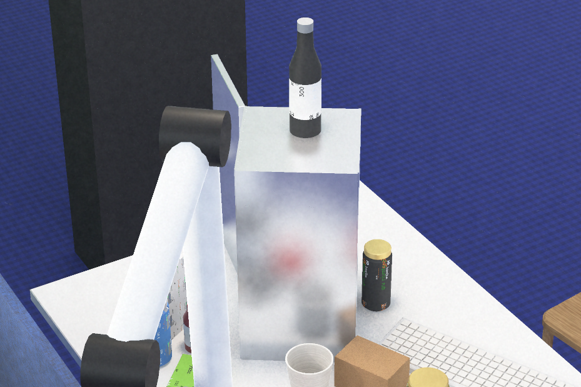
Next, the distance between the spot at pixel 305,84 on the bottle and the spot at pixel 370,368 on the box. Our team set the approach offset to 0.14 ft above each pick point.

1.8 ft

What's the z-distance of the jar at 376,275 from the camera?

10.1 ft

